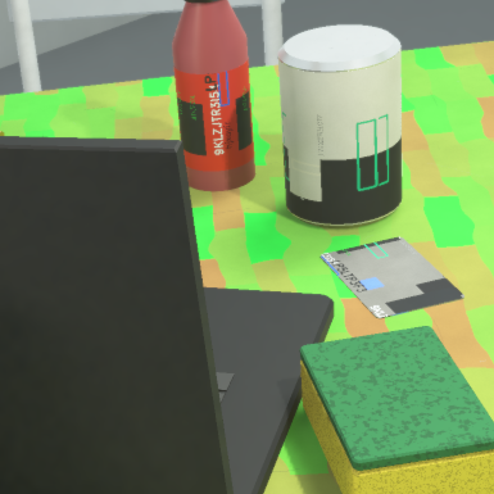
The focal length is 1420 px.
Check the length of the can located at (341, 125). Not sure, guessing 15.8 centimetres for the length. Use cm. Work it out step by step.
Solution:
Depth: about 88.6 cm
Edge pixels: (339, 26), (341, 227)
Apparent span = sqrt((341 - 339)^2 + (227 - 26)^2) = 201 px
Actual span = depth * apparent span / focal length = 88.6 * 201 / 1420 = 12.5 cm
